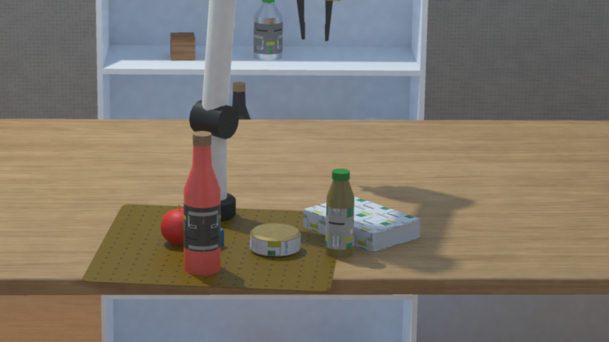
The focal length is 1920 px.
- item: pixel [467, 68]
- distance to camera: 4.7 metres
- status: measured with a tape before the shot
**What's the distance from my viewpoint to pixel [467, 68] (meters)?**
You said it's 4.7 meters.

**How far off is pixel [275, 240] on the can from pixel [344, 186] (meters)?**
It comes to 0.11 meters.

